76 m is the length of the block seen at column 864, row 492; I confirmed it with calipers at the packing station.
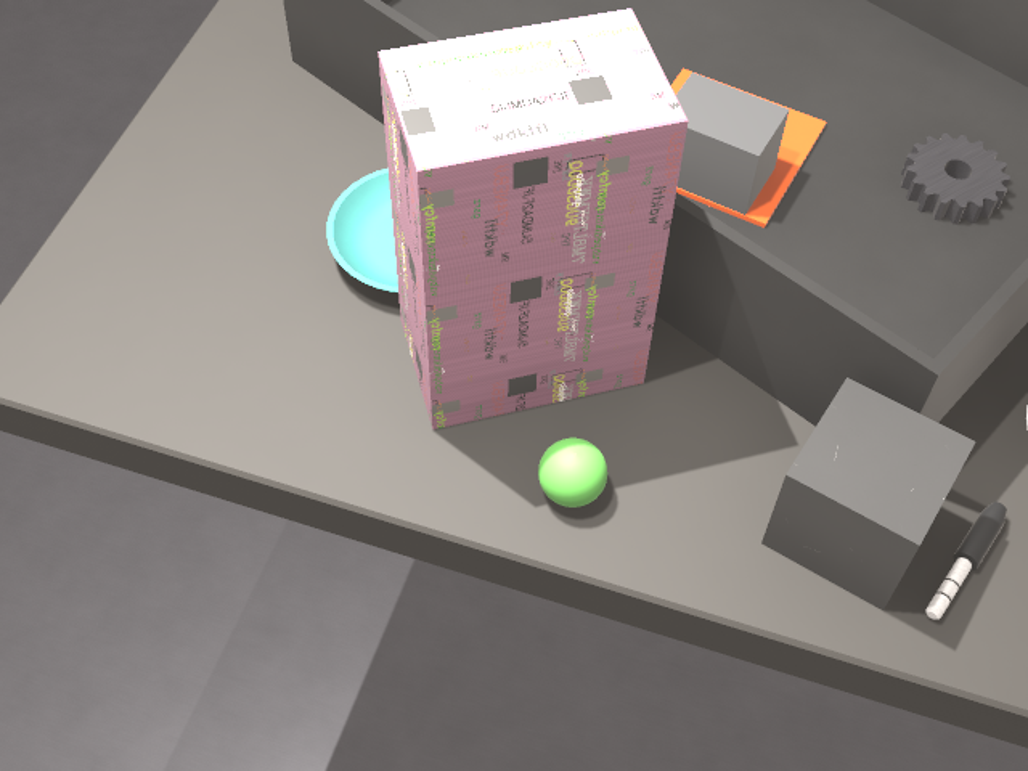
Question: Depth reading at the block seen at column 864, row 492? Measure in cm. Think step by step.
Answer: 76 m can't be right, so I'll go by the picture.
Physical size: about 7.6 cm
Edges: (817, 574), (909, 408)
Apparent size = sqrt((909 - 817)^2 + (574 - 408)^2) = 190 px
Focal length: about 1310 px
Distance from the camera = focal length * physical size / apparent size = 1310 * 7.6 / 190 = 52.4 cm
